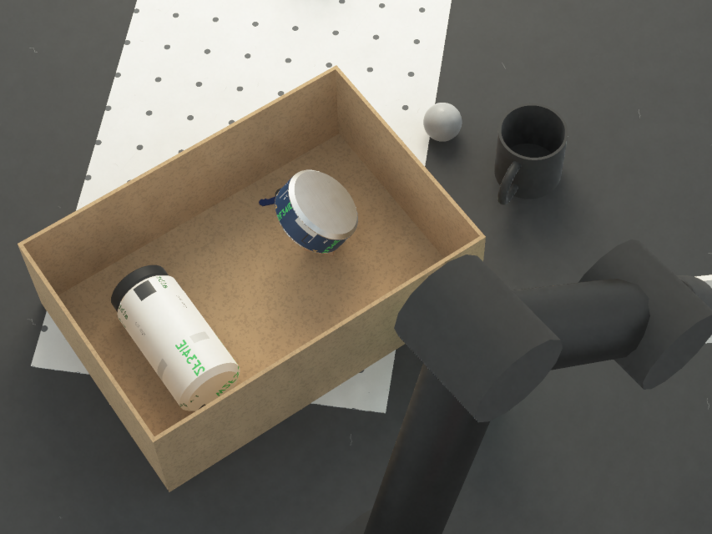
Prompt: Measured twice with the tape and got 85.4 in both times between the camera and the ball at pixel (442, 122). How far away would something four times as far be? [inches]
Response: 341.6 in.

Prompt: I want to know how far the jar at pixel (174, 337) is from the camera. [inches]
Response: About 77 in.

